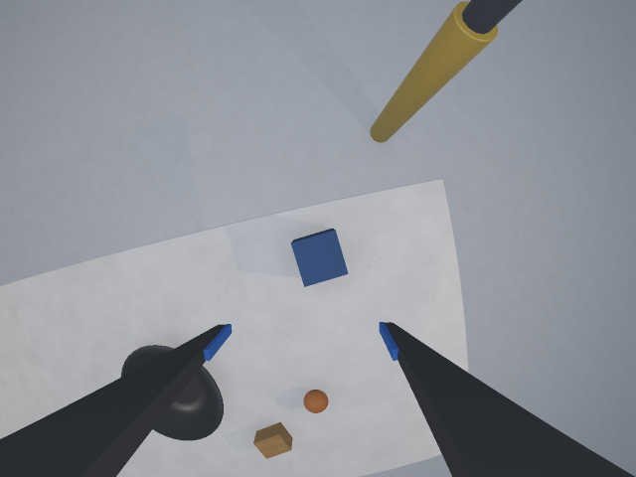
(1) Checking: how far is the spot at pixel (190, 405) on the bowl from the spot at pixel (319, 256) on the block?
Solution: 36 cm
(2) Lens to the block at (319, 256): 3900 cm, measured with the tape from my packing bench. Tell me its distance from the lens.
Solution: 3900 cm can't be right. It looks like about 41.4 cm.
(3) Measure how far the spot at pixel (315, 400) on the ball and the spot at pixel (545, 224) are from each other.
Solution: 148.1 cm
